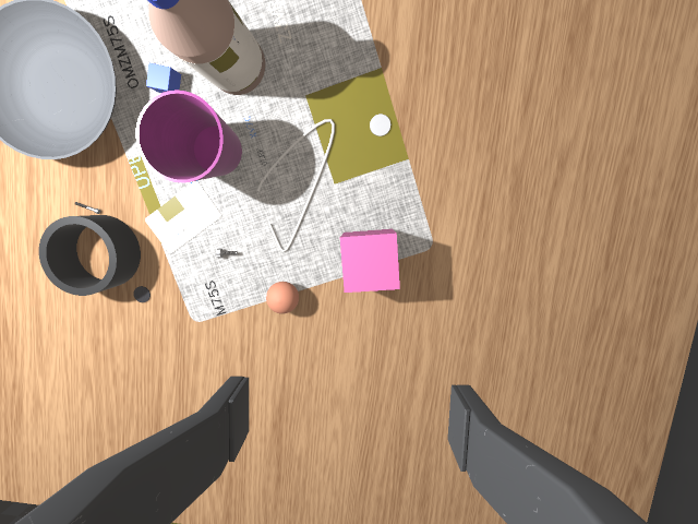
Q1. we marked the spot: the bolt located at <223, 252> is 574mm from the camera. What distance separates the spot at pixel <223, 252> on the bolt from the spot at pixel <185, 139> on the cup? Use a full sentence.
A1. The direct distance between the spot at pixel <223, 252> on the bolt and the spot at pixel <185, 139> on the cup works out to 166mm.

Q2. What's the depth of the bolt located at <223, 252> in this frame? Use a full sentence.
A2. Measured from the camera, the bolt located at <223, 252> is 574mm away.

